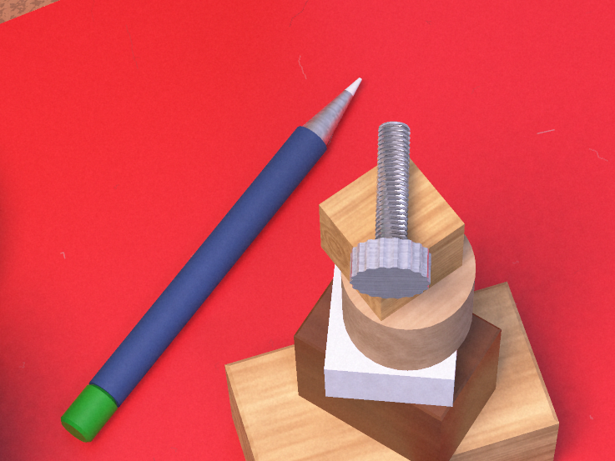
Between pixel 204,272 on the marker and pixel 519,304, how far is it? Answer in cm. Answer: About 9.6 centimeters.
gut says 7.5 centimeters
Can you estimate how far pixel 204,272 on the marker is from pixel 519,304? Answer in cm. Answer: About 9.6 centimeters.
